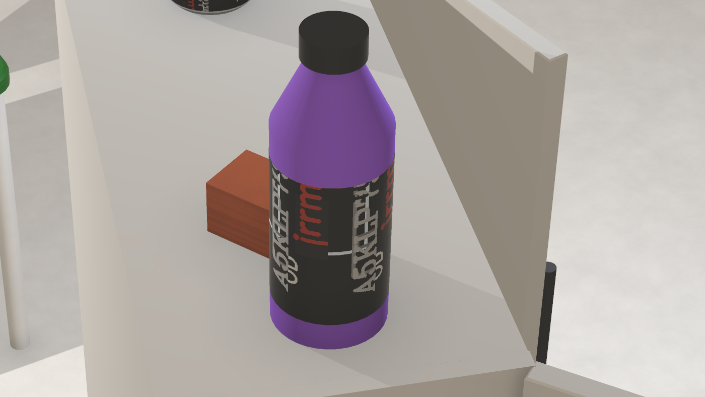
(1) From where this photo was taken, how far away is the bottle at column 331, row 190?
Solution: 86 centimeters
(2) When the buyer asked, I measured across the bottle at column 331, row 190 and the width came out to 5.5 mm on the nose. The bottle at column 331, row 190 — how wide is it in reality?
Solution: It looks closer to 5.5 centimeters, so I'd double-check that 5.5 mm.
